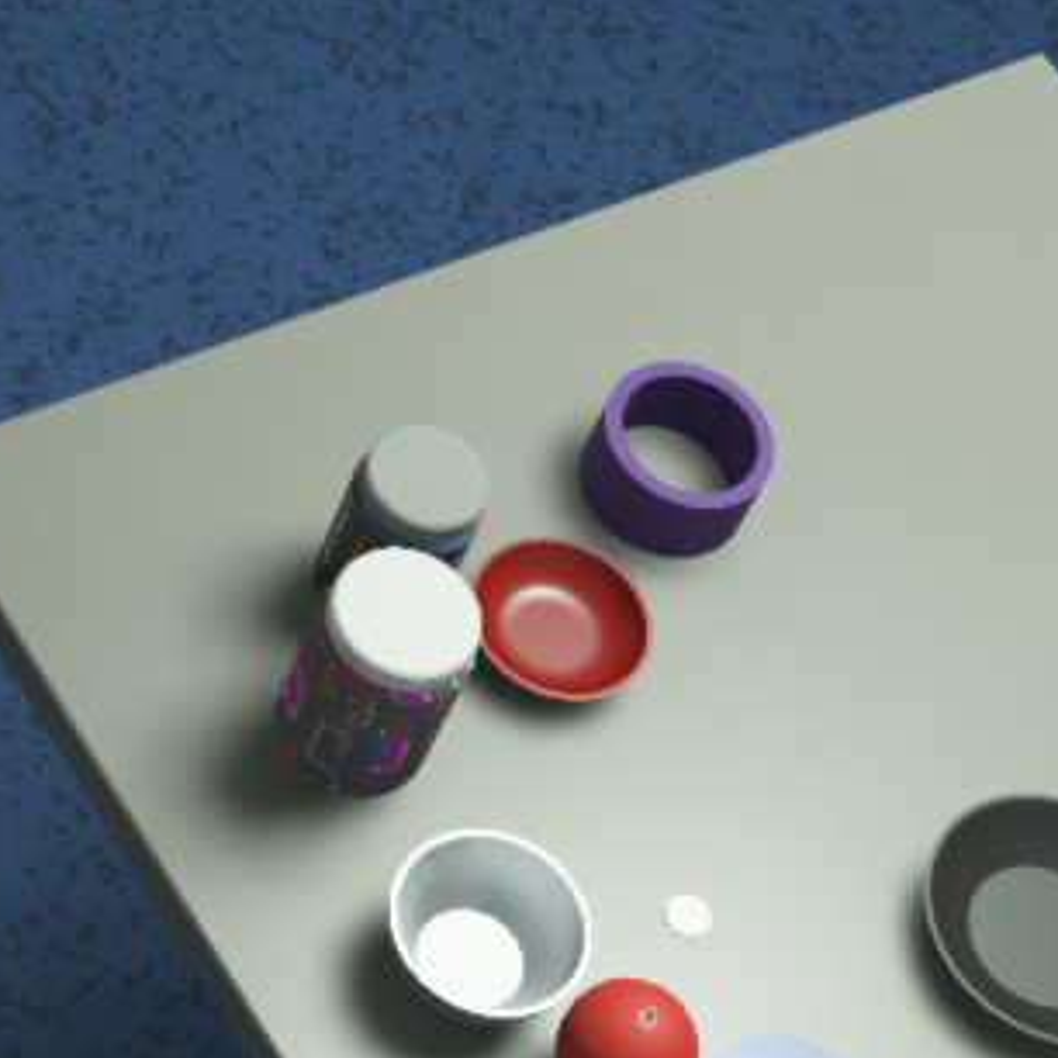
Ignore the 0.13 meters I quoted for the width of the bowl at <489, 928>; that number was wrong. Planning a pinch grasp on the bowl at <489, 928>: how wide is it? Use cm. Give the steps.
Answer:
Distance from the camera ≈ 194.4 cm
Endpoints: (414, 854), (558, 999)
Size in the image = √((558 − 414)² + (999 − 854)²) = 204 px
Focal length ≈ 4040 px
Actual size = distance from the camera × size in the image / focal length = 194.4 × 204 / 4040 = 9.8 cm
